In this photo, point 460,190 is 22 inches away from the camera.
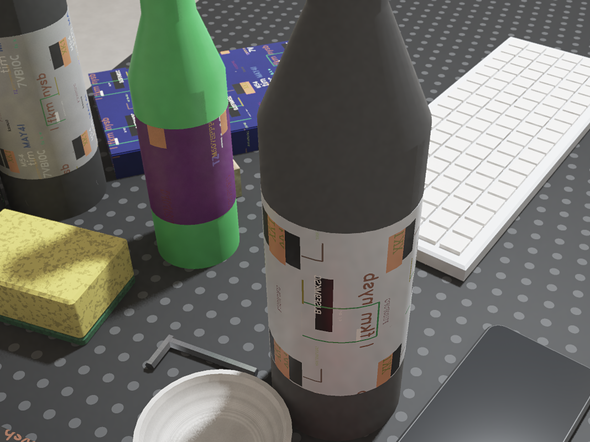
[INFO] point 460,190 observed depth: 22 inches
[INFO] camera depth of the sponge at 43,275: 18 inches
